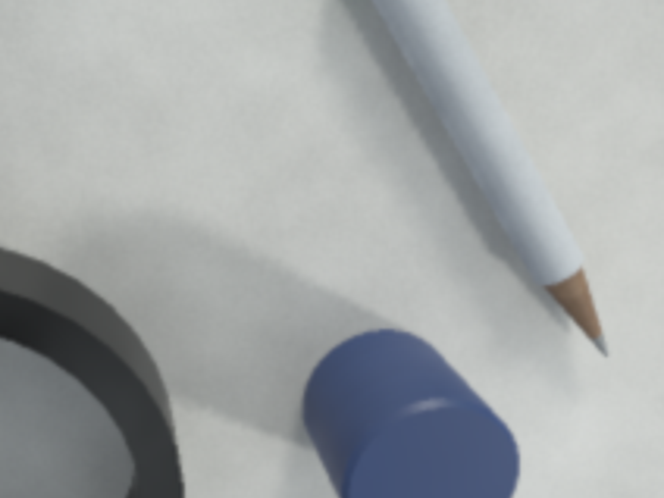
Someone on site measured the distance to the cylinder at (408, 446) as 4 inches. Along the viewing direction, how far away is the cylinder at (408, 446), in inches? 4 inches
